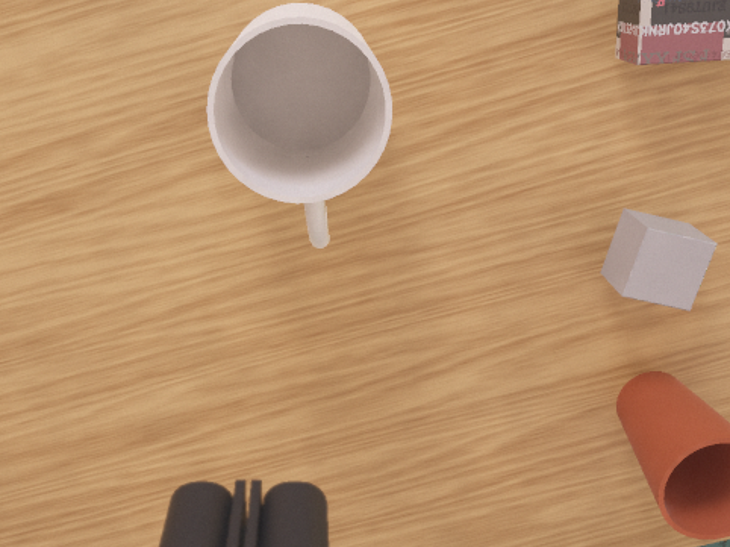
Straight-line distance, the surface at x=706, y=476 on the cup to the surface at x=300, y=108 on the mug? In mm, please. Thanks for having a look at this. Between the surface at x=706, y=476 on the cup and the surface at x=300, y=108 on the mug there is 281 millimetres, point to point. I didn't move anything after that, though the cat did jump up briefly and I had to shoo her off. 281 millimetres.
